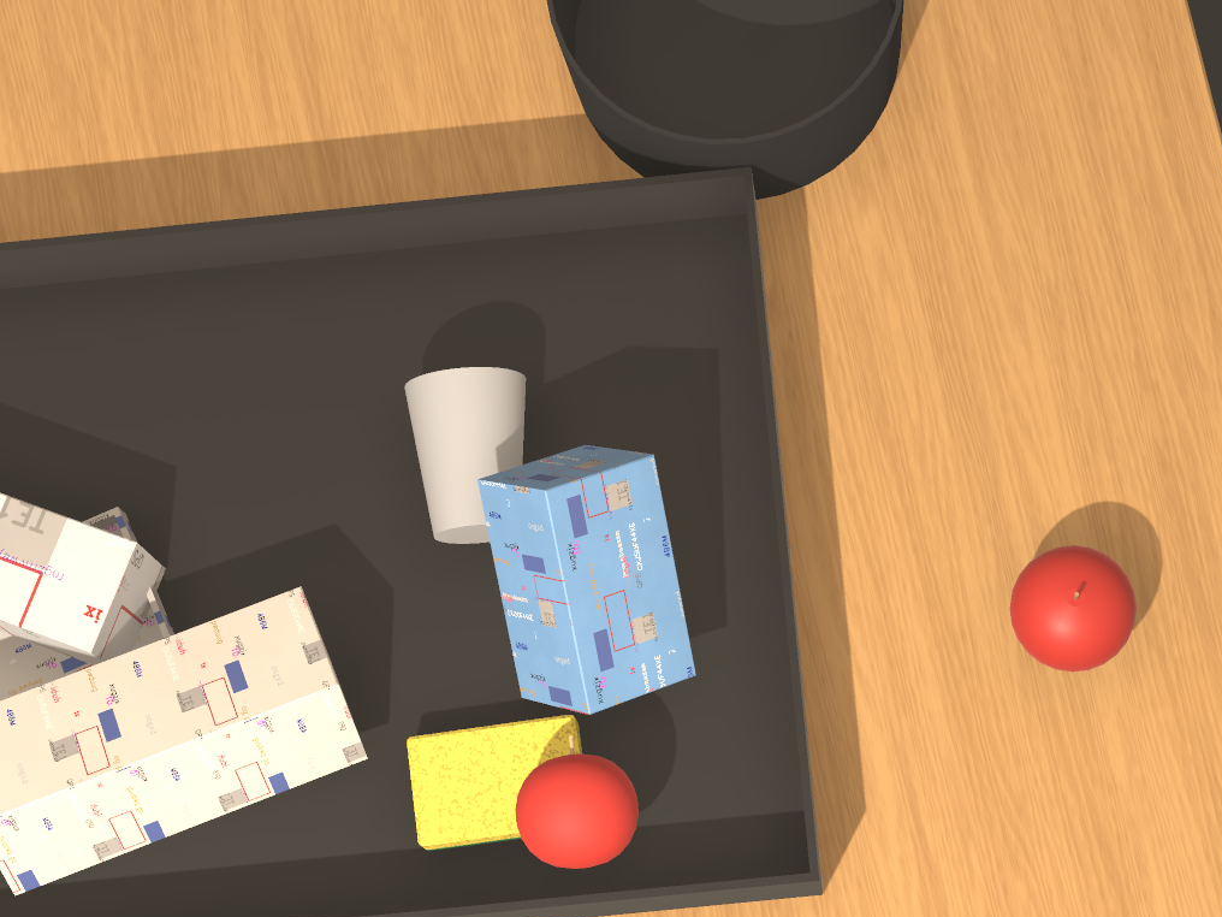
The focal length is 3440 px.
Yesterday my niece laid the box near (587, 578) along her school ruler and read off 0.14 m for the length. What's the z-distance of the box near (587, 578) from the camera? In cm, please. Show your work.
Actual size = 14.0 cm, as given
Edges: (563, 453), (613, 706)
Size in pixels = √((613 - 563)² + (706 - 453)²) = 258 px
Distance = focal length · actual size / size in pixels = 3440 · 14.0 / 258 = 186.7 cm
